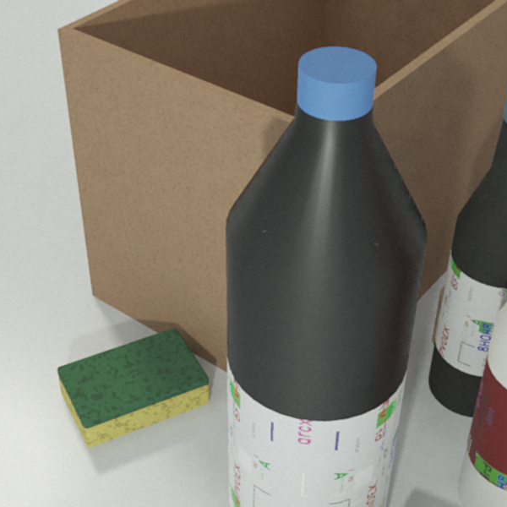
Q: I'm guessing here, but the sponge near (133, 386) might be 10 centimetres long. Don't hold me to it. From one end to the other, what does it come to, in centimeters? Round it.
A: Approximately 9 centimetres.
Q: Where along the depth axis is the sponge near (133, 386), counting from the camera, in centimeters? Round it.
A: Estimated at 62 centimetres.
